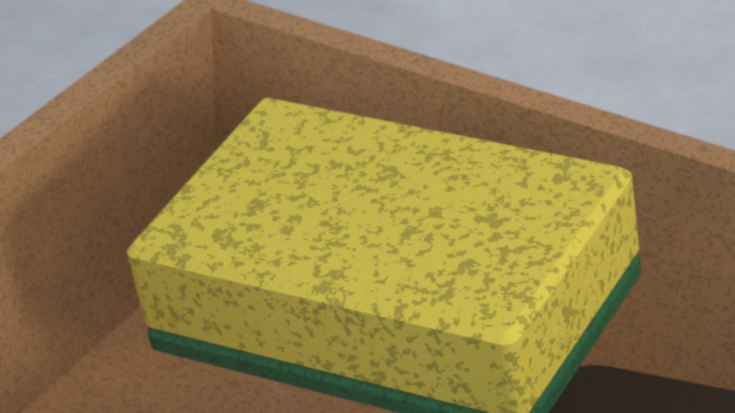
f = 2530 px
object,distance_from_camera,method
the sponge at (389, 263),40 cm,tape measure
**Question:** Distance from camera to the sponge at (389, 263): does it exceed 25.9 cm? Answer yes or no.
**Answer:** Yes

